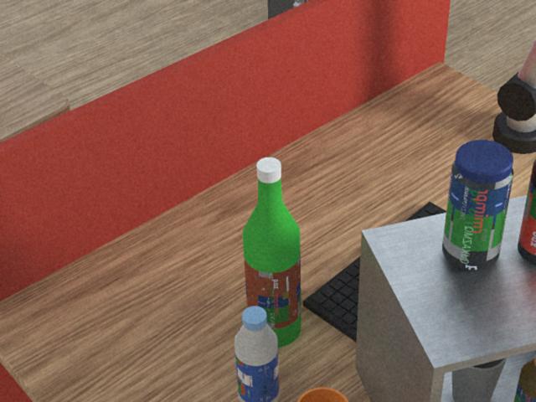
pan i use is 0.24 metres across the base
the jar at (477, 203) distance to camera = 1.04 metres.
